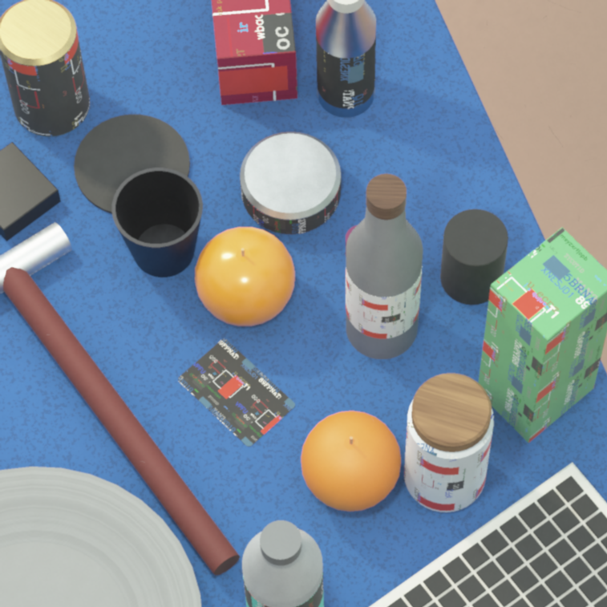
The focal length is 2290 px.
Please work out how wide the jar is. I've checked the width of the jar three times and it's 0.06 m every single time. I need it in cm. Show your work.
Physical size ~ 6.0 cm (given)
So the width is 6.0 cm.
